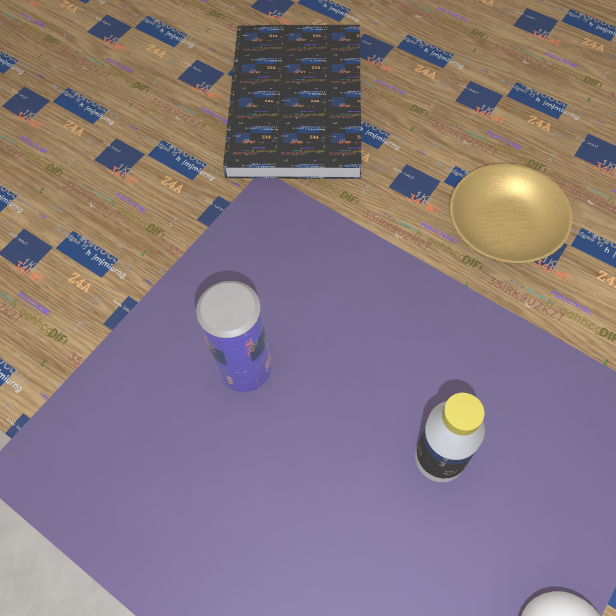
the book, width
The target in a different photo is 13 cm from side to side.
15.5 cm
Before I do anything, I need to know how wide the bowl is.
12.6 cm
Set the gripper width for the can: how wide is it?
5 cm
